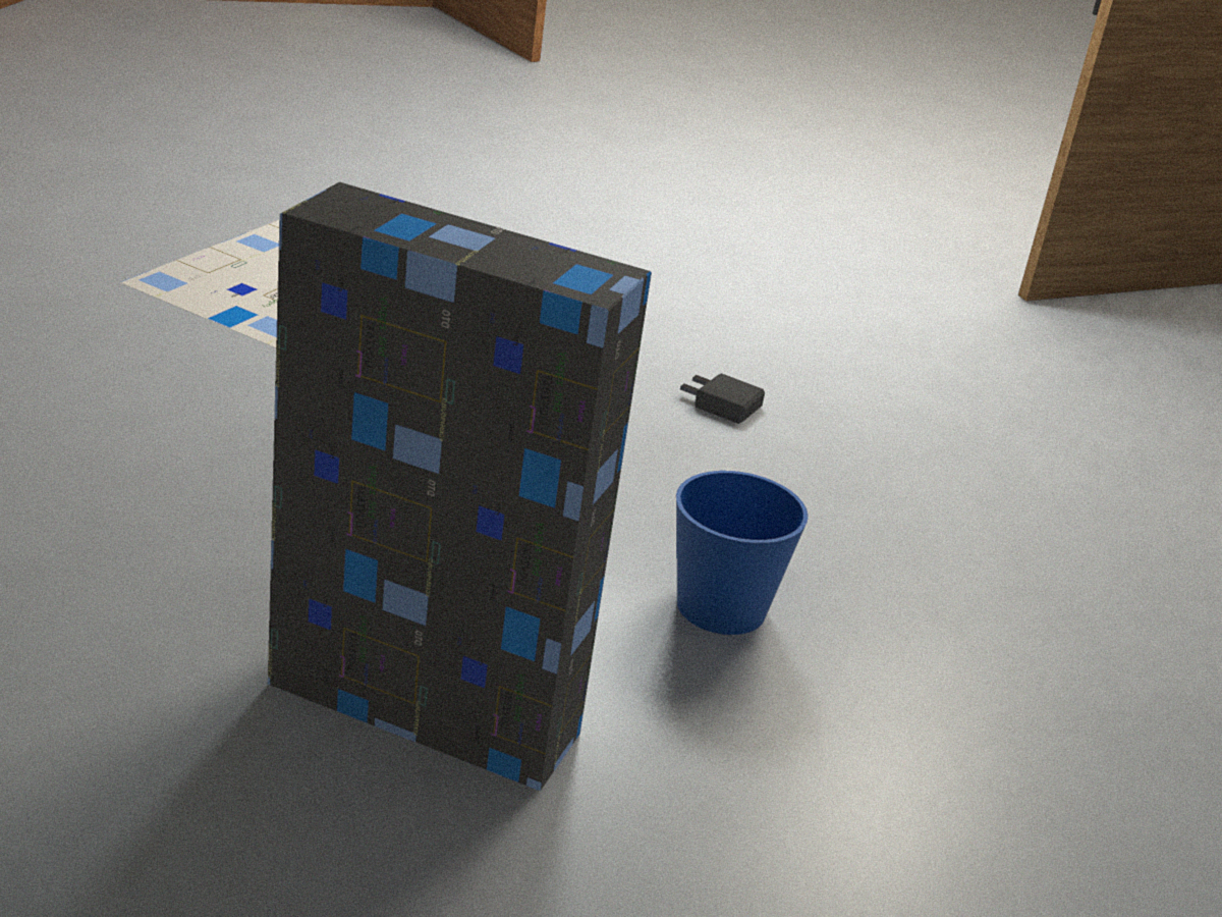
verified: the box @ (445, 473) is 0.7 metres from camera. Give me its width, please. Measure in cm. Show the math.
Distance from the camera = 70.0 cm (given)
Edges: (273, 460), (614, 513)
Size in pixels = √((614 - 273)² + (513 - 460)²) = 345 px
Focal length ≈ 1570 px
True size = distance from the camera · size in pixels / focal length = 70.0 · 345 / 1570 = 15.4 cm
